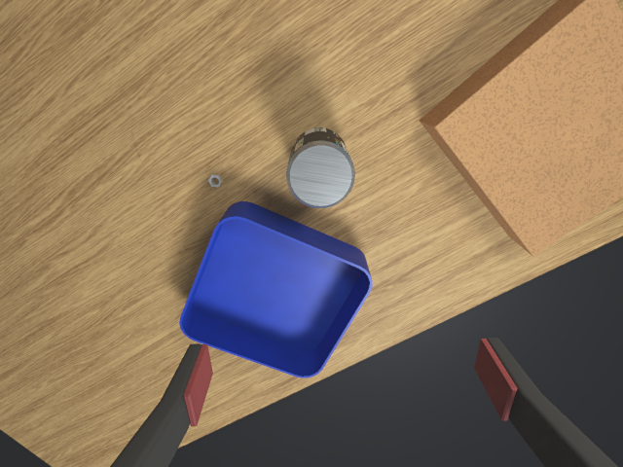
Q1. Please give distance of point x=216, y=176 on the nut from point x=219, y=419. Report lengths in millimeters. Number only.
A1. 471

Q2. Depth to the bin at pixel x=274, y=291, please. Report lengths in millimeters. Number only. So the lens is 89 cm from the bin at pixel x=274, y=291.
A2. 890

